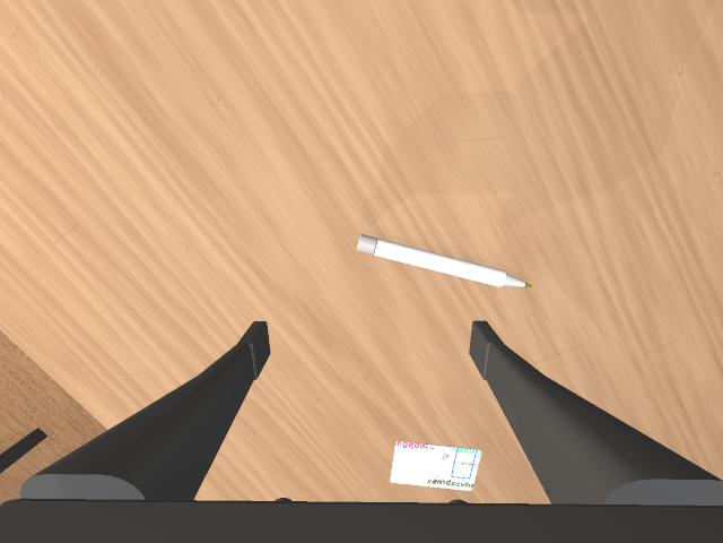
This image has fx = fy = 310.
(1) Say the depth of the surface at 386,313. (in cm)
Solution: about 27.4cm
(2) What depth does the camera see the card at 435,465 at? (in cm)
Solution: about 31.8cm
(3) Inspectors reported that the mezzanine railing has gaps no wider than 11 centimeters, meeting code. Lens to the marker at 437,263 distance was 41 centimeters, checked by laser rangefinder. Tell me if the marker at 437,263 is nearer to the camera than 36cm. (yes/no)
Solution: no
